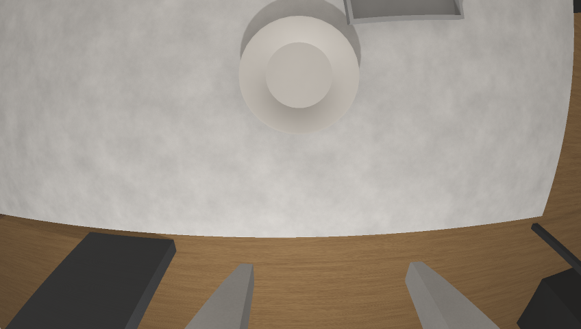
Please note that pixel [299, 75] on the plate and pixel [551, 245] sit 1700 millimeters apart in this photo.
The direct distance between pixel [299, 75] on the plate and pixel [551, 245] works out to 1700 millimeters.
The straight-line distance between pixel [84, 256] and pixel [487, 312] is 2485 millimeters.
